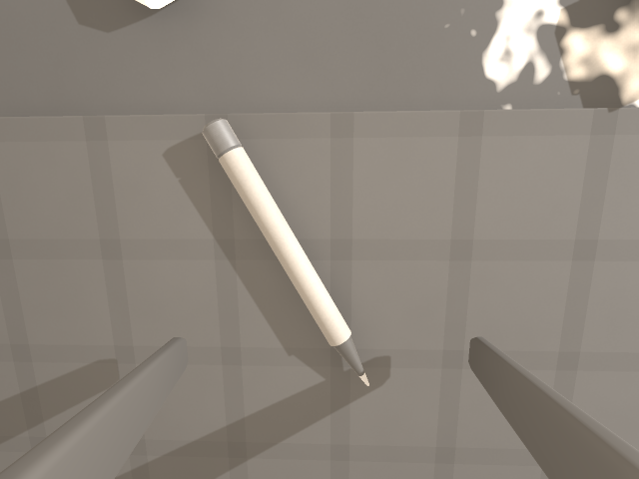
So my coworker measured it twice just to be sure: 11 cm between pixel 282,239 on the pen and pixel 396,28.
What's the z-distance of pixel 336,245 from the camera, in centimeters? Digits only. 16
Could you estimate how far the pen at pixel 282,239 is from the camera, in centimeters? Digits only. 14
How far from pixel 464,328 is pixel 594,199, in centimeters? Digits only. 9
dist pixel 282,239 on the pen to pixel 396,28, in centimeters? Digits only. 11
